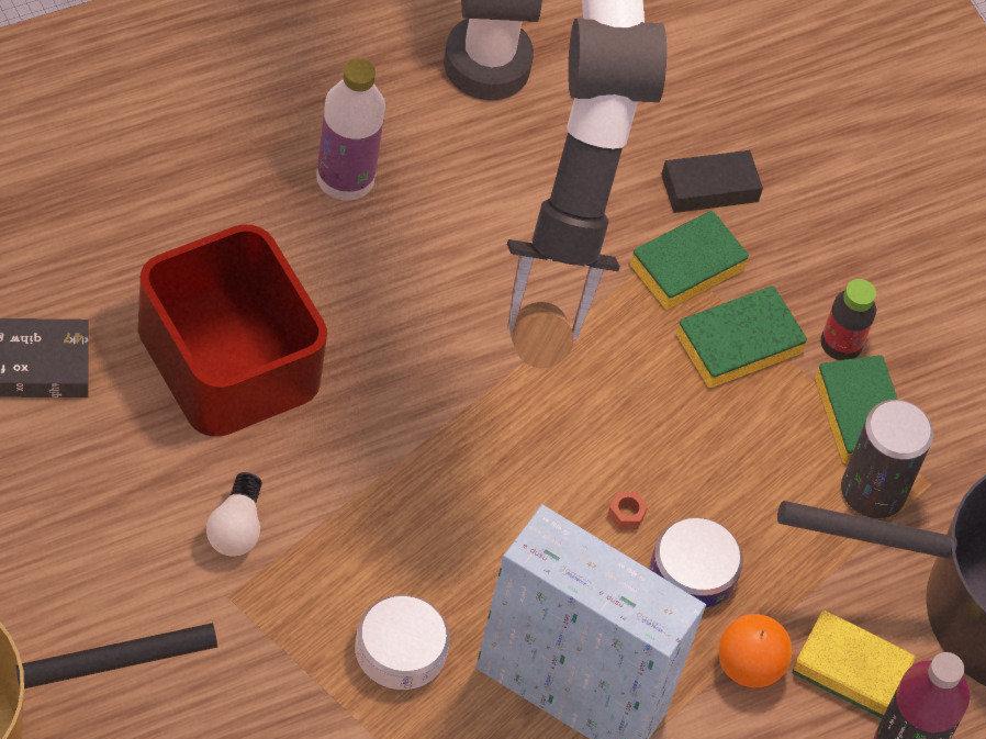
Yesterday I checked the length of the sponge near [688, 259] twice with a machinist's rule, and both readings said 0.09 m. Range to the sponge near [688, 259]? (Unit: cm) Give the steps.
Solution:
Actual size ≈ 9.0 cm (your figure)
Edges: (644, 282), (733, 237)
Size in pixels = √((733 - 644)² + (282 - 237)²) = 100 px
Focal length ≈ 3240 px
Depth = focal length · actual size / size in pixels = 3240 · 9.0 / 100 = 291.6 cm
